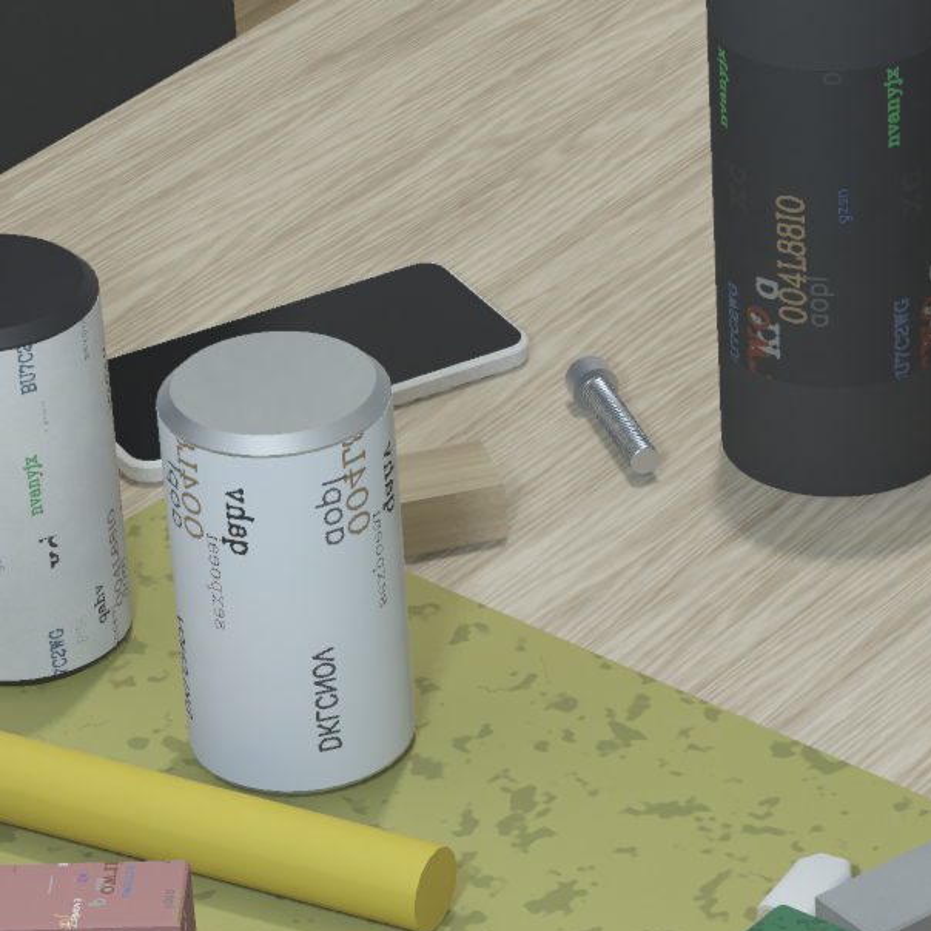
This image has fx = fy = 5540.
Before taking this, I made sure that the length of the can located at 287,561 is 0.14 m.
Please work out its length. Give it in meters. 0.14 m
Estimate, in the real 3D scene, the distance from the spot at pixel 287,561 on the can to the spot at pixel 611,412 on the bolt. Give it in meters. 0.24 m
